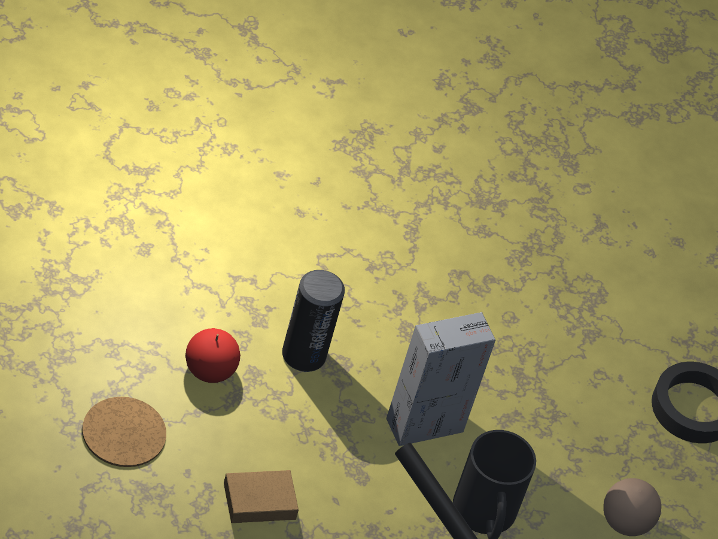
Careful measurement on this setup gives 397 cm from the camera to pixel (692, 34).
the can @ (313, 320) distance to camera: 341 cm.
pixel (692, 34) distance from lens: 397 cm.
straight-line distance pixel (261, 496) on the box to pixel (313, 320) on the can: 22 cm.
